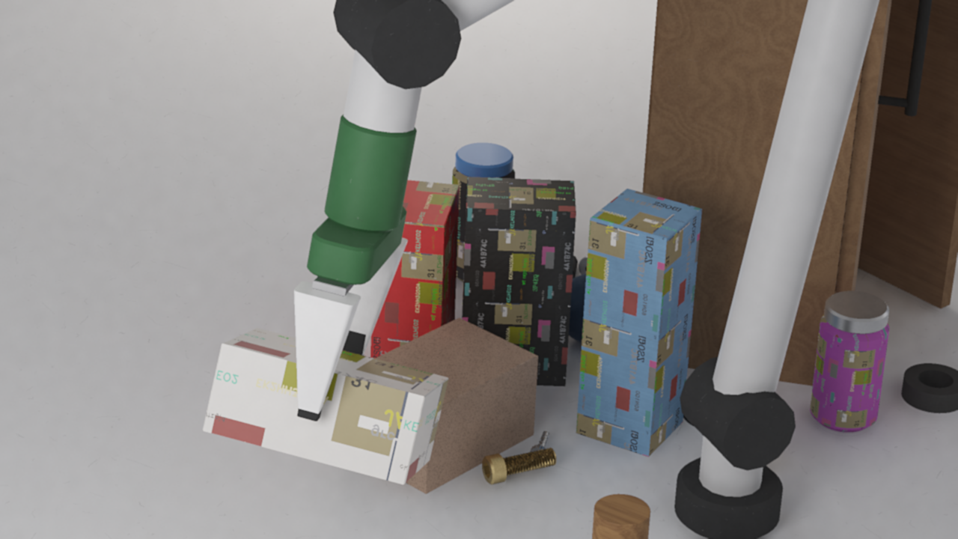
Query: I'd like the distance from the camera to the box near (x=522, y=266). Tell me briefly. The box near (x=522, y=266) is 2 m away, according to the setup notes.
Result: According to the information above, 2 m.
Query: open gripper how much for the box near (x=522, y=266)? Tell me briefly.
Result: 0.09 m wide.
